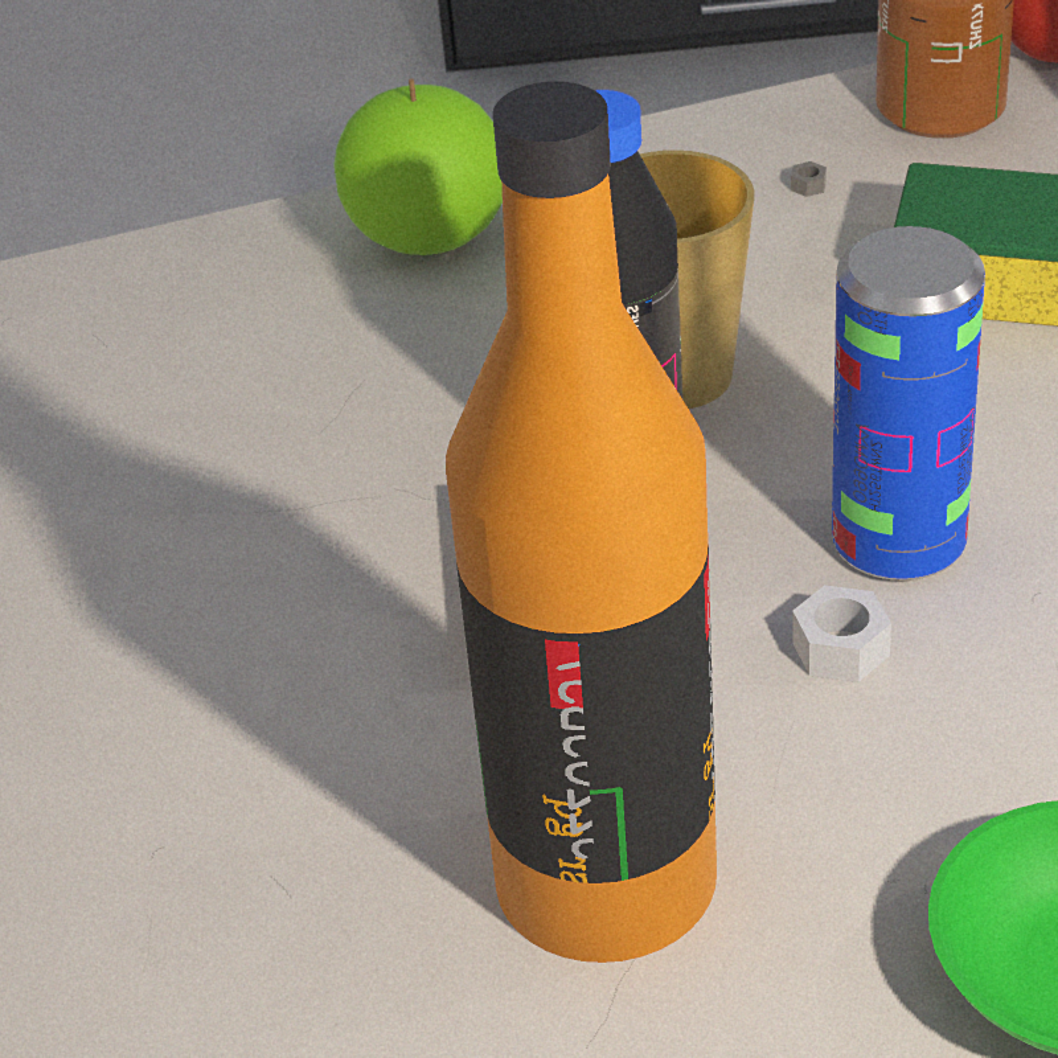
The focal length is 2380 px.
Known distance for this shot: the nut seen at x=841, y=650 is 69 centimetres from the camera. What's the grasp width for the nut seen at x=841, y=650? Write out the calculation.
Depth = 69.0 cm (your figure)
Edge pixels: (792, 627), (889, 639)
Span in pixels = sqrt((889 - 792)^2 + (639 - 627)^2) = 98 px
True span = depth * span in pixels / focal length = 69.0 * 98 / 2380 = 2.8 cm
